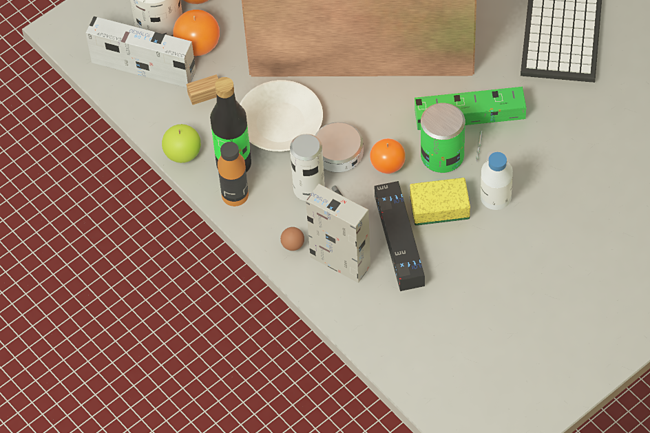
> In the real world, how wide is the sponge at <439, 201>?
Probably around 0.3 ft.
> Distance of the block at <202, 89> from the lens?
The depth is 13.4 ft.
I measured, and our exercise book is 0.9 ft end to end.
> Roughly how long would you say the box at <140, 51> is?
That's around 0.6 ft.
